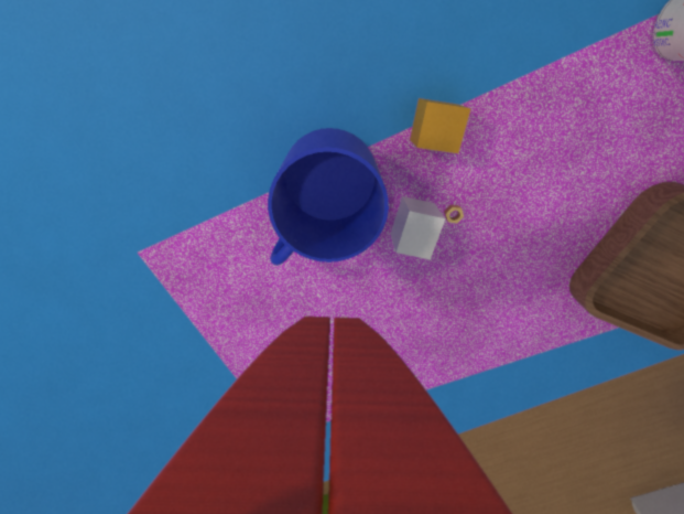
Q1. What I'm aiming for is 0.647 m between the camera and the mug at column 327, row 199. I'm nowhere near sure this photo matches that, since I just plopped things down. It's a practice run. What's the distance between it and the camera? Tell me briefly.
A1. It's 0.367 m away.

